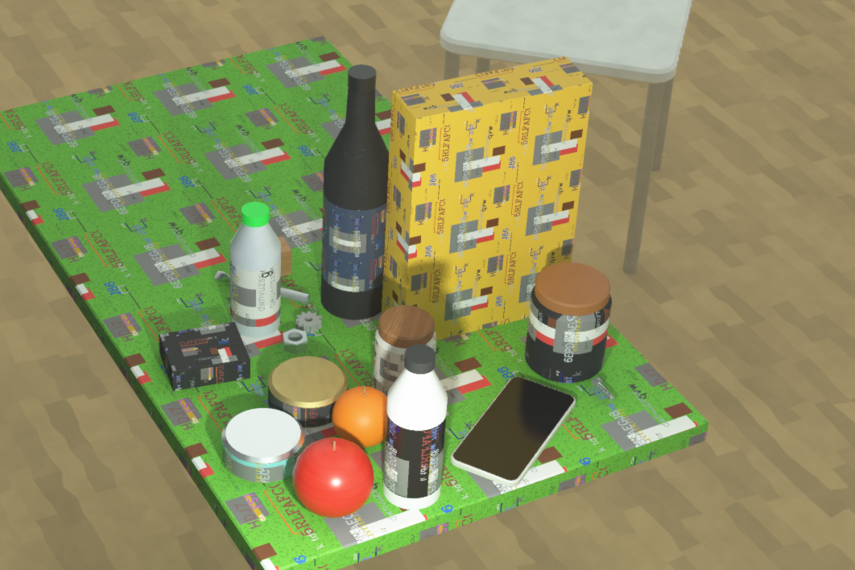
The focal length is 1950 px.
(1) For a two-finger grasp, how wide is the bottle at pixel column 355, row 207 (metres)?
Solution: Roughly 0.07 m.
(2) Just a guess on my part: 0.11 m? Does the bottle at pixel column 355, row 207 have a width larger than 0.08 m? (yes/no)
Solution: No.
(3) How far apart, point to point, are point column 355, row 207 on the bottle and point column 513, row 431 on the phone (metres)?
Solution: Roughly 0.3 m.
